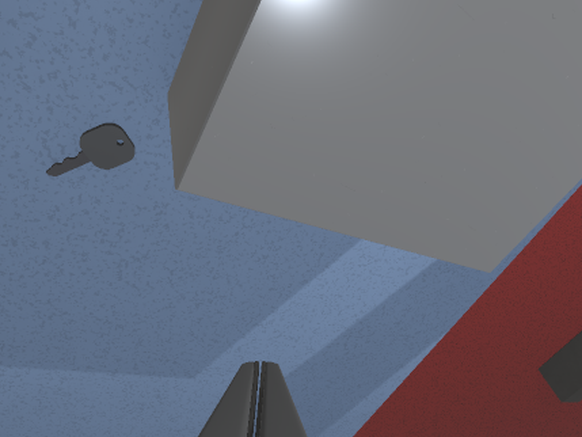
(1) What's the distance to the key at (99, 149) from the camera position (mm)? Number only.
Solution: 265
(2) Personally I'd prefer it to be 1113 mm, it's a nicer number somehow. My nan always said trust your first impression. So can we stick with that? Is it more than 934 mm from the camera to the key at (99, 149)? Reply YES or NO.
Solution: NO
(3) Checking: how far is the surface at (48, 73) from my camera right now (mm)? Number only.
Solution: 236
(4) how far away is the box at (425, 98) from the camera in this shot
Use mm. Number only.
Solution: 188
